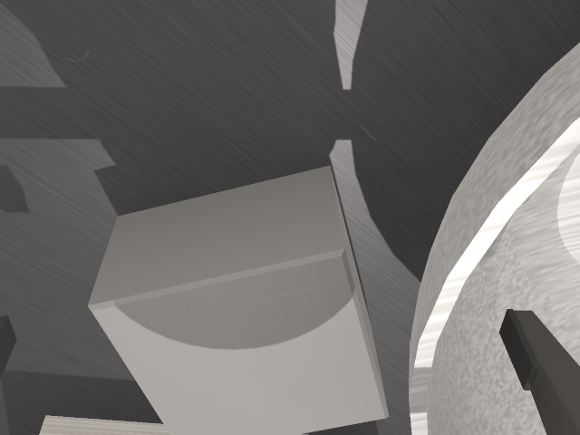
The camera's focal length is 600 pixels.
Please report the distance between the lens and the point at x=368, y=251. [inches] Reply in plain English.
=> Its depth is about 6.4 inches.
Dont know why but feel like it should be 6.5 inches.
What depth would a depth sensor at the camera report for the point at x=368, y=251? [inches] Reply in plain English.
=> 6.4 inches from the camera.
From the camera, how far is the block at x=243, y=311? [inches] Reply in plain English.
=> Roughly 5 inches from the viewpoint.
